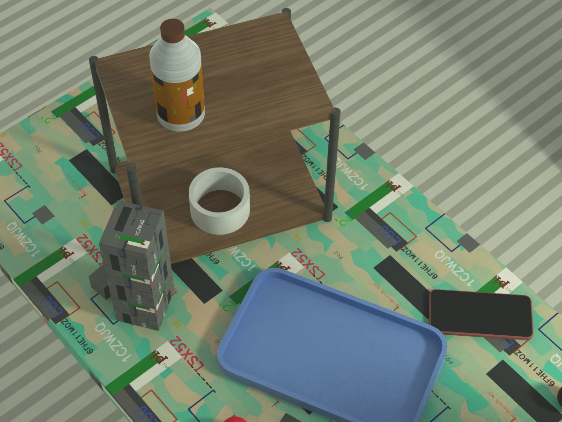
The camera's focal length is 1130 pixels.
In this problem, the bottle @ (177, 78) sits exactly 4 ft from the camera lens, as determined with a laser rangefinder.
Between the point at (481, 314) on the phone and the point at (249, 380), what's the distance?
1 ft
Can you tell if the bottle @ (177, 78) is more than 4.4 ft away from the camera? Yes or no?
No
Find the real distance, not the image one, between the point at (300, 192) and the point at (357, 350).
0.8 ft
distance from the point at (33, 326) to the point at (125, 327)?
2.5 ft
